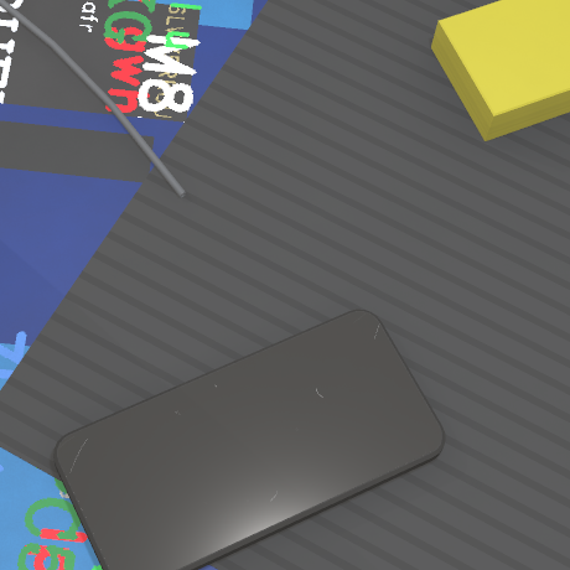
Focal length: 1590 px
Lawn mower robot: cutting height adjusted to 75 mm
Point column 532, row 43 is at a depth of 745 mm.
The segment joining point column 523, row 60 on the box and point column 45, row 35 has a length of 225 mm.
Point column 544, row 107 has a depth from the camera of 741 mm.
